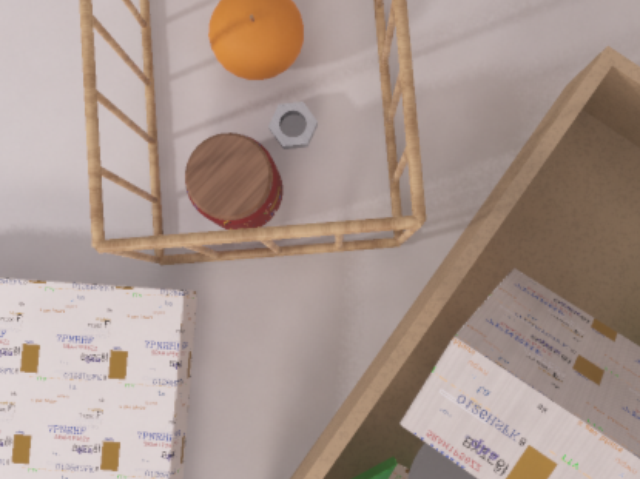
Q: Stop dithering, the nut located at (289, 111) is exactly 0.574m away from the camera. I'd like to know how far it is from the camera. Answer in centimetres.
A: 57.4 centimetres.
